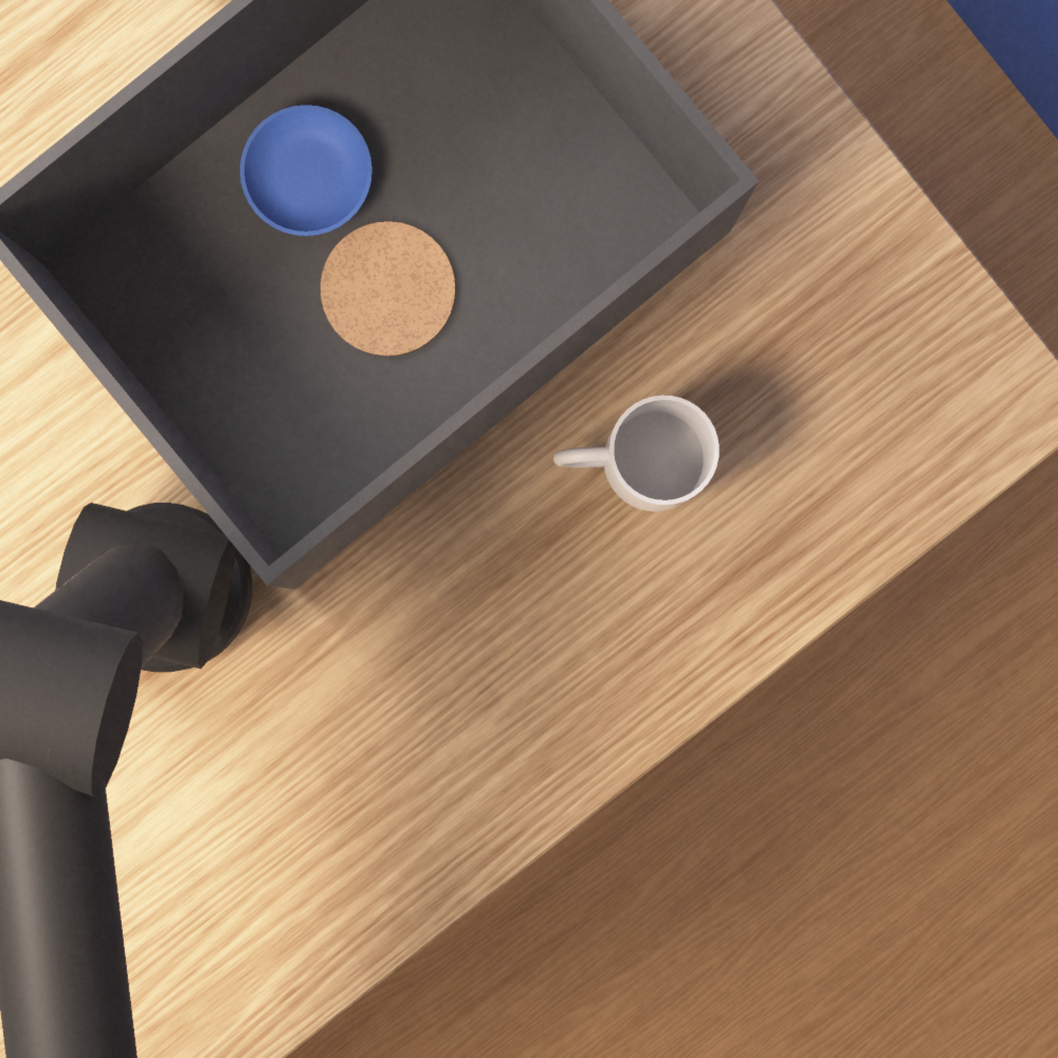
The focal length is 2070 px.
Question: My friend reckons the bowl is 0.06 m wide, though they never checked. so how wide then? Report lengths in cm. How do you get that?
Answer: Distance from the camera ≈ 145.5 cm
Edges: (259, 124), (351, 216)
Size in pixels = √((351 − 259)² + (216 − 124)²) = 130 px
Physical size = distance from the camera × size in pixels ÷ focal length = 145.5 × 130 ÷ 2070 = 9.1 cm
